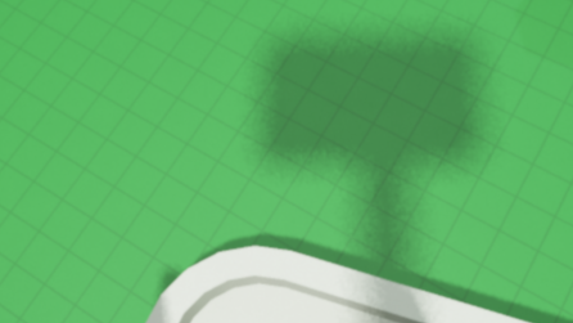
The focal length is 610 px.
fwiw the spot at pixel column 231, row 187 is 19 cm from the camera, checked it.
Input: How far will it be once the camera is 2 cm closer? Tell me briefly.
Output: That would be 17 cm.
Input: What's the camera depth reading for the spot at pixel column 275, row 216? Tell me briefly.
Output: It's 18.6 cm away.
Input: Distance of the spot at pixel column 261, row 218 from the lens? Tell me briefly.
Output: It's 18.6 cm away.
